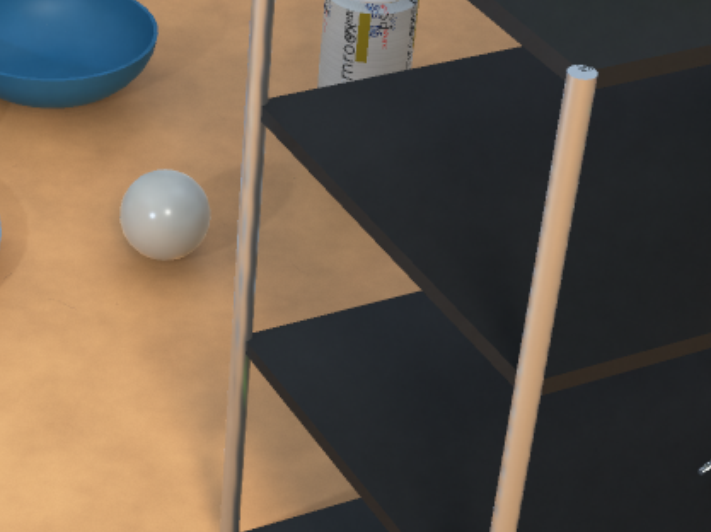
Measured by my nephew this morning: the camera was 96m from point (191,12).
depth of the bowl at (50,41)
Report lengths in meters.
1.498m.
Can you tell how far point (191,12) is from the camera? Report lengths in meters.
96m can't be right. It looks like about 1.569m.
